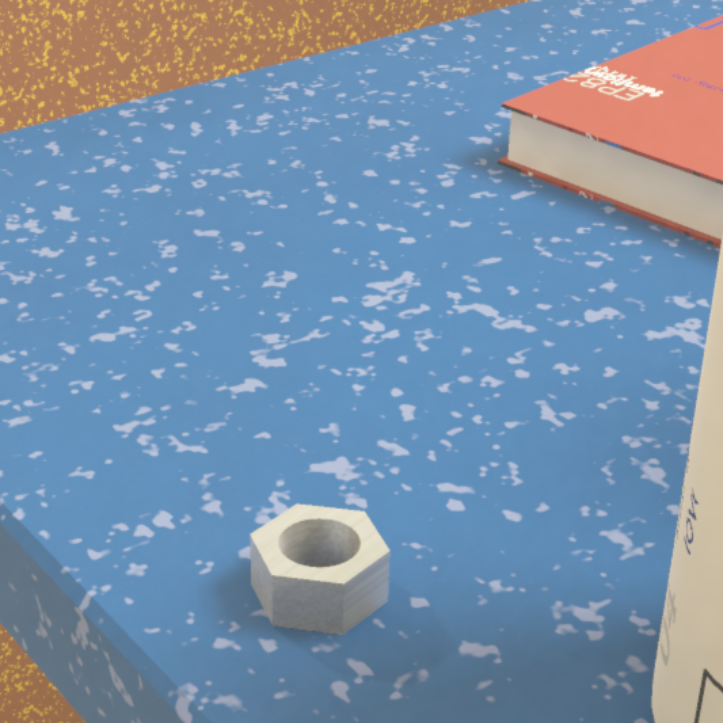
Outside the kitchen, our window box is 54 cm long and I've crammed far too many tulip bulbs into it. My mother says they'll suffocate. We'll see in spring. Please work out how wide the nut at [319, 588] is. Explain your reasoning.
Distance from the camera ~ 25.7 cm
Endpoints: (251, 569), (388, 569)
Apparent size = 388 - 251 = 137 px
Focal length ~ 1660 px
Physical size = distance from the camera * apparent size / focal length = 25.7 * 137 / 1660 = 2.1 cm
